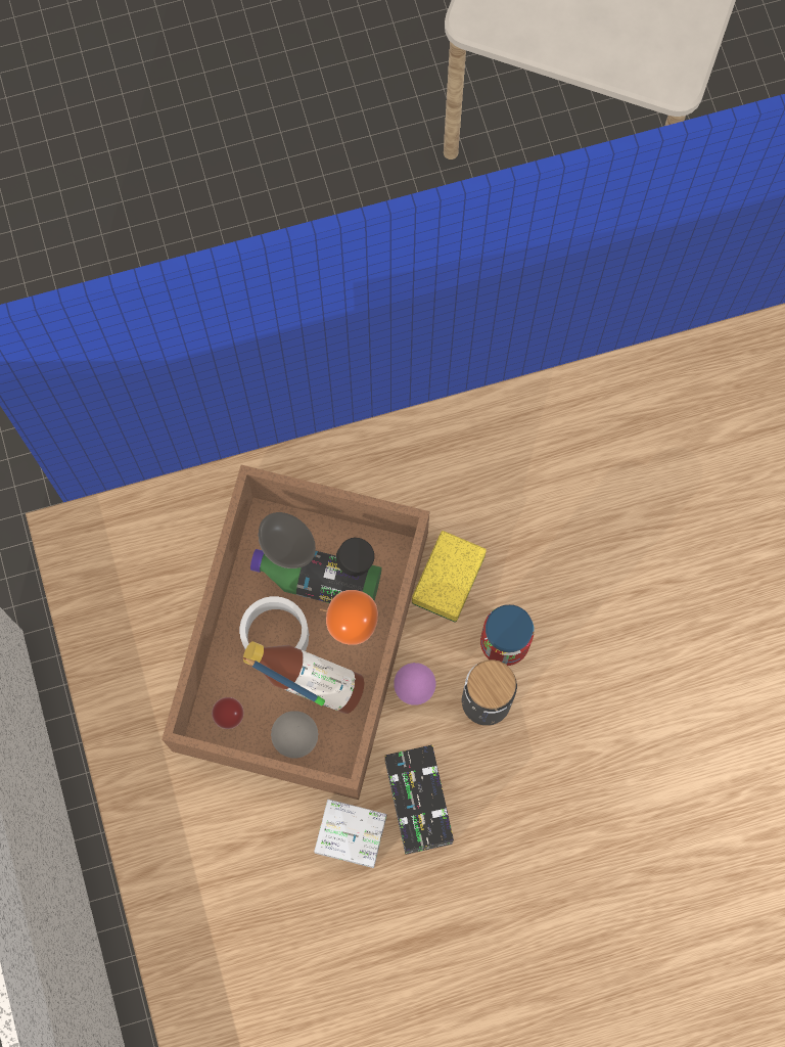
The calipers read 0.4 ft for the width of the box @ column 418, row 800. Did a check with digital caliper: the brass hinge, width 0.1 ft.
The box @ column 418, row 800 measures 0.4 ft across.
